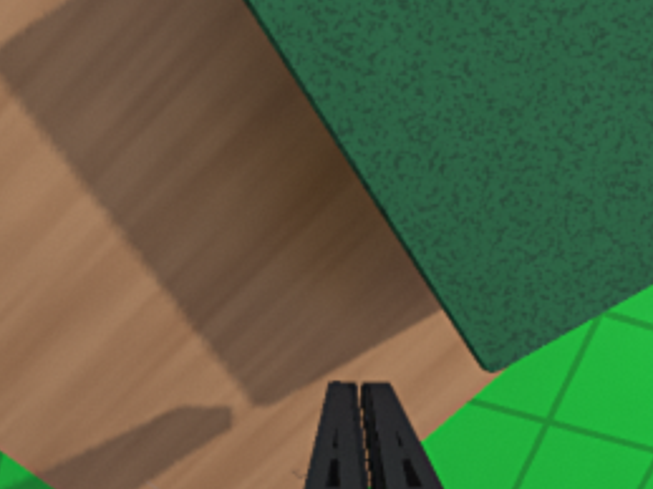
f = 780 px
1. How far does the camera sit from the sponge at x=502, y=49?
12.6 centimeters
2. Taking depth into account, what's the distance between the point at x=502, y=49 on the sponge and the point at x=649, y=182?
3.6 centimeters
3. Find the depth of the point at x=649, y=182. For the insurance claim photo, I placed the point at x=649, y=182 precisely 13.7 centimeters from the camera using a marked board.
13.7 centimeters
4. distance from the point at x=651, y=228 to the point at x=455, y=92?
4.4 centimeters
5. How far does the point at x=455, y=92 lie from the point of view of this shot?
12.9 centimeters
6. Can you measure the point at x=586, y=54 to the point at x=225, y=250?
8.5 centimeters
